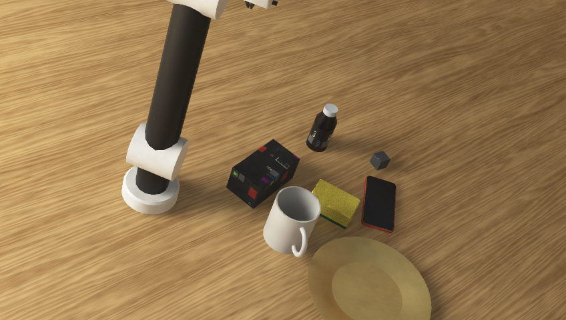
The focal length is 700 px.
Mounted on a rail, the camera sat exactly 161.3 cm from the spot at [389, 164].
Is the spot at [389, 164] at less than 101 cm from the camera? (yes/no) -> no
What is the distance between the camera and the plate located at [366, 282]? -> It's 134.9 cm away.
